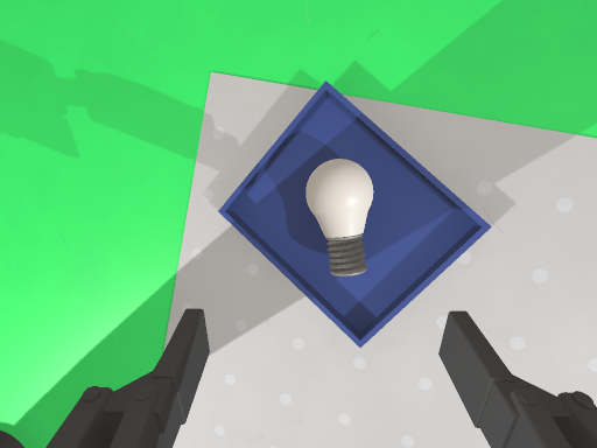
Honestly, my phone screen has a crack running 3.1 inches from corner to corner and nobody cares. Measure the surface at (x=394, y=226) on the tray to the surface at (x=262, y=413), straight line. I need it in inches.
7.6 inches
